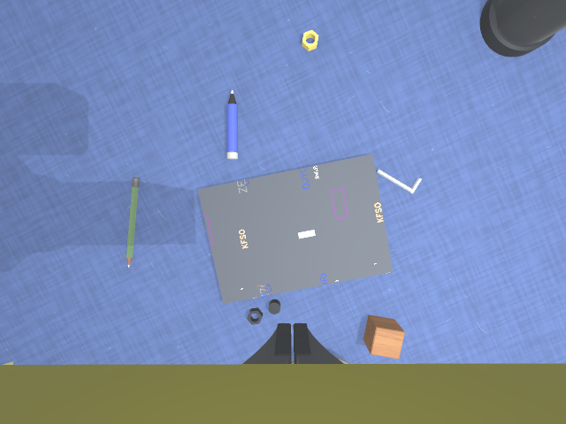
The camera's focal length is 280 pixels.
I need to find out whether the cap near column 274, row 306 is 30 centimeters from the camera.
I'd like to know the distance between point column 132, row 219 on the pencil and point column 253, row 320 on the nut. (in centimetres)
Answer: 22 centimeters
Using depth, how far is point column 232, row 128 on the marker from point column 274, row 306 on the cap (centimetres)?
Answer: 25 centimeters
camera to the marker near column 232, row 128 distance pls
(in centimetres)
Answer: 37 centimeters
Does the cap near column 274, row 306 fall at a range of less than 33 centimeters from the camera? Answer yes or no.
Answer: No
